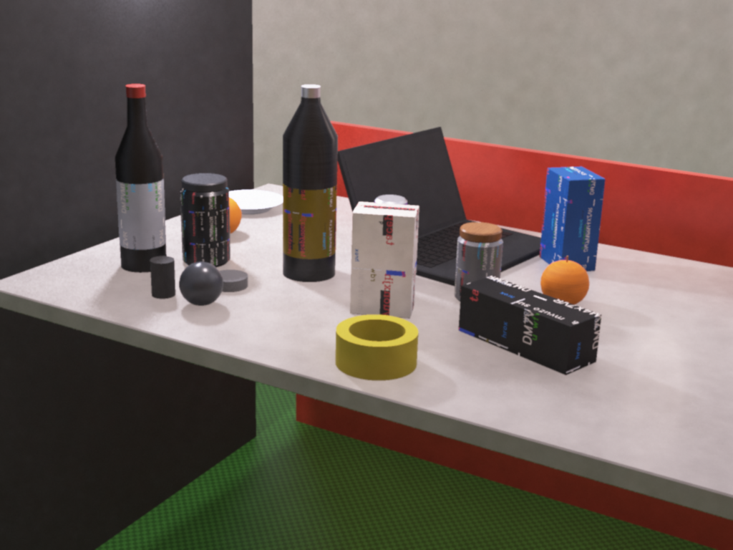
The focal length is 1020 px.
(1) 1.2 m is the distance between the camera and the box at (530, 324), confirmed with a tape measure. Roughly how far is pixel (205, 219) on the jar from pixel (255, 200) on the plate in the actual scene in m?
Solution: 0.37 m
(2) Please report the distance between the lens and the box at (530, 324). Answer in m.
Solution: 1.2 m
